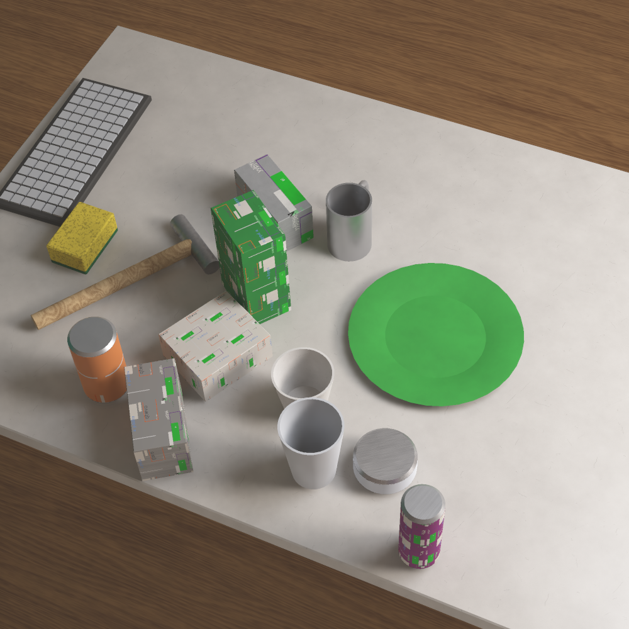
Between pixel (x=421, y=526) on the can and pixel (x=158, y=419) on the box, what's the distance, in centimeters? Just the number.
38
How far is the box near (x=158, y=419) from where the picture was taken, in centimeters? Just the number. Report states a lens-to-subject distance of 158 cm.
158
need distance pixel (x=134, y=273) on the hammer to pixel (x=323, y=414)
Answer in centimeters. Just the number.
41
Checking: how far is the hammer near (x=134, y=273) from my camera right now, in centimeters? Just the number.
180
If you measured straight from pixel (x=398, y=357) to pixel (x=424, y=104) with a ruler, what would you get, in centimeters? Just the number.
162
